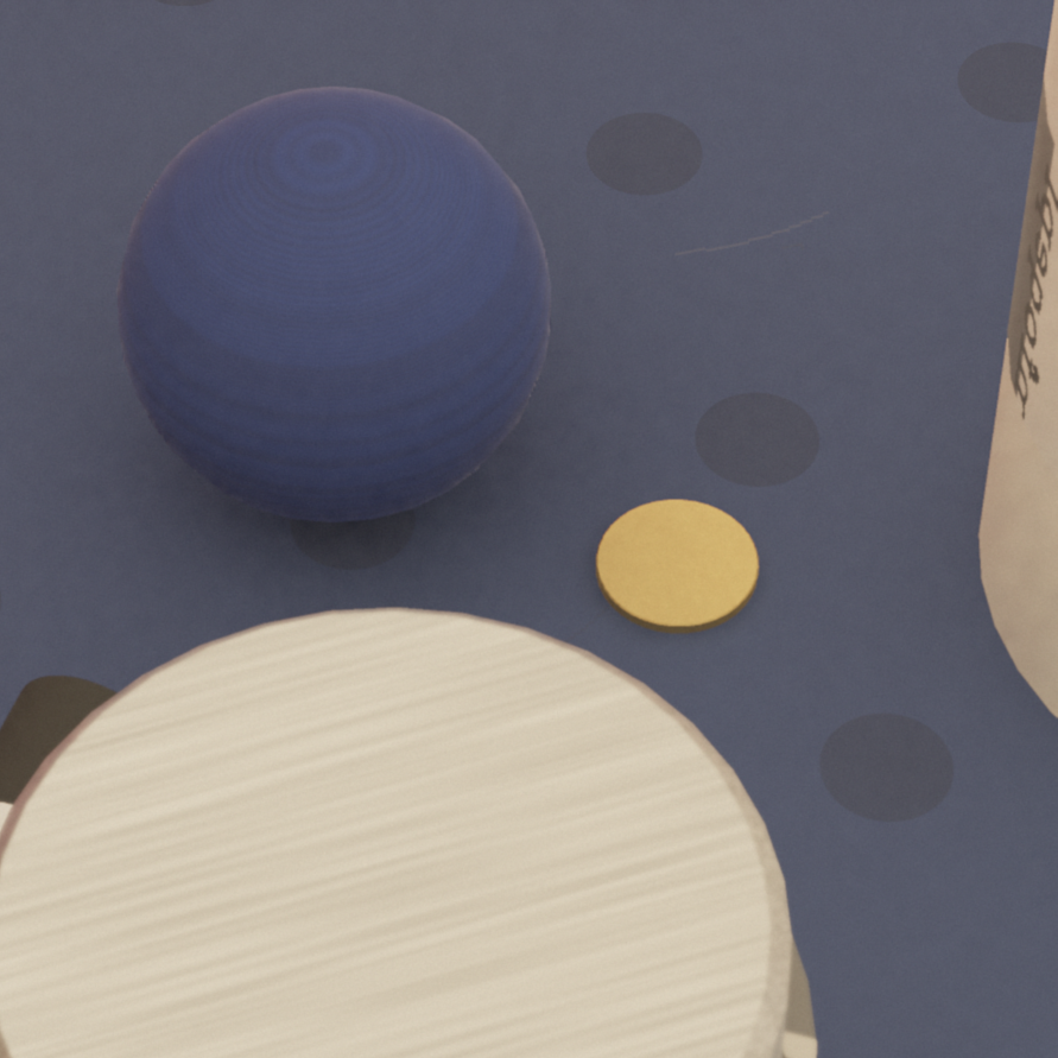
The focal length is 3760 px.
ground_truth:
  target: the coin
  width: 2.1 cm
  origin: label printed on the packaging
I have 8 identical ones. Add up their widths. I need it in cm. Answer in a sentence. Going by the figure you gave, it's 16.8 cm.
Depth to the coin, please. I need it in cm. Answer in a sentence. Seen from the camera, the coin lies at a depth of 49 cm.
